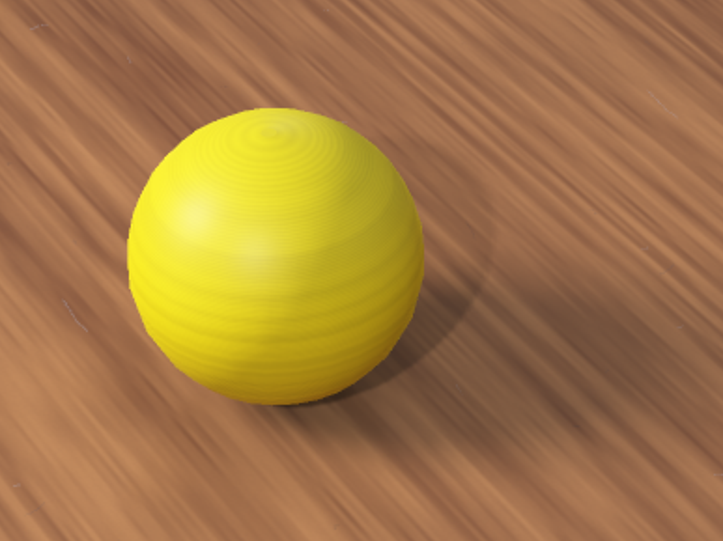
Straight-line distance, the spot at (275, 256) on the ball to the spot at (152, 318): 3.6 cm.
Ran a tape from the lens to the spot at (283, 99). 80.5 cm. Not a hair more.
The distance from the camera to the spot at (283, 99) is 80.5 cm.
